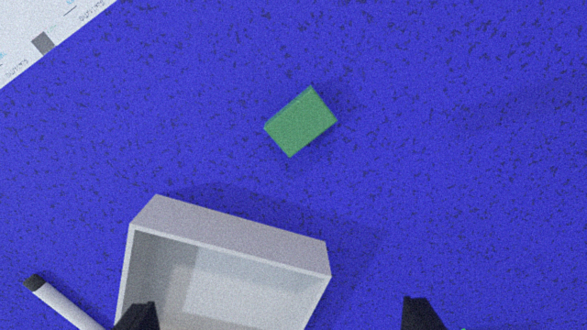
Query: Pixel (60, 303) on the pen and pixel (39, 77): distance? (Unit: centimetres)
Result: 18.4 centimeters
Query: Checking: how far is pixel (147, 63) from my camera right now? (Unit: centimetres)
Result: 16.8 centimeters
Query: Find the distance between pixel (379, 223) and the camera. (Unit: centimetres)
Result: 21.6 centimeters
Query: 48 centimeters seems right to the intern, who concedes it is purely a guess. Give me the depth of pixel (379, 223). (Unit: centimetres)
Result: 21.6 centimeters
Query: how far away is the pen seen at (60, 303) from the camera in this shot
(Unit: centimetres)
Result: 23.3 centimeters
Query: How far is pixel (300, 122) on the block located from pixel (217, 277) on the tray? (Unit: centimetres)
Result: 14.9 centimeters
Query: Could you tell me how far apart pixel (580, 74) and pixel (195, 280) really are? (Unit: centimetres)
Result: 30.5 centimeters
